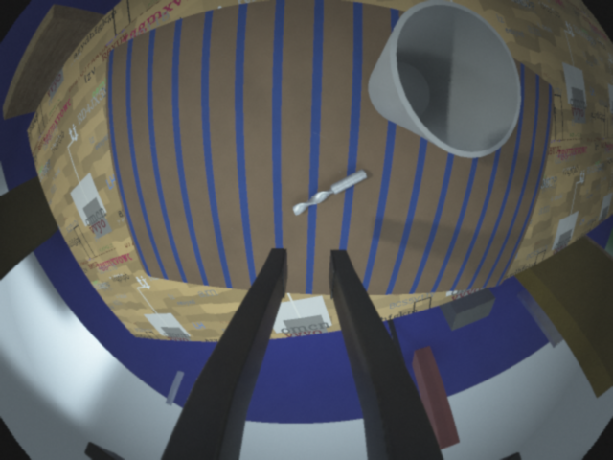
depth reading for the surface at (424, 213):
21cm
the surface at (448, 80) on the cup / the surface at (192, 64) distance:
22cm
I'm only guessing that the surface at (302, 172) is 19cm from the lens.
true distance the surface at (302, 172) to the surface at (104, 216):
29.1cm
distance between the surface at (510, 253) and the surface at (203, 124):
42.1cm
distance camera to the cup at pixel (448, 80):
12cm
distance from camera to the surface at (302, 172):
19.7cm
